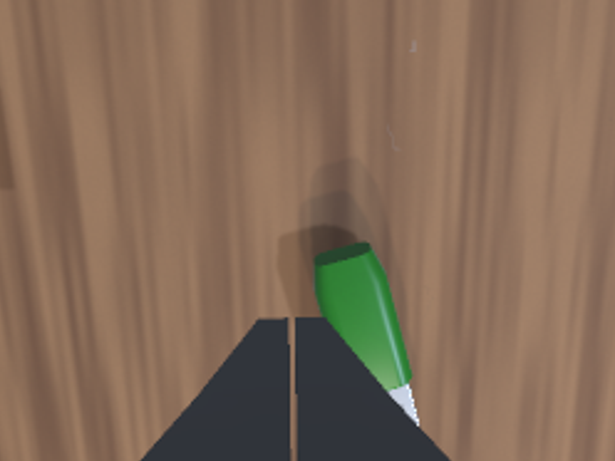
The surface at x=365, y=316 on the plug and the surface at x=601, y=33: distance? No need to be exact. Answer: 7 cm
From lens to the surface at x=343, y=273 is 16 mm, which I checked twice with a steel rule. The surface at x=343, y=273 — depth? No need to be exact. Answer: It looks closer to 16 cm, so I'd double-check that 16 mm.
